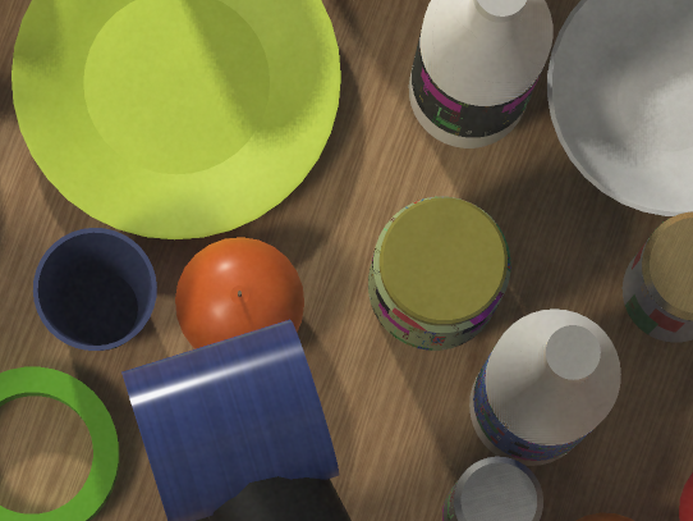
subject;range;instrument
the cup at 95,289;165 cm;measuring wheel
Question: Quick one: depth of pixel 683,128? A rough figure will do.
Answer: 167 cm

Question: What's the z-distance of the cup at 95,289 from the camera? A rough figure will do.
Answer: 165 cm

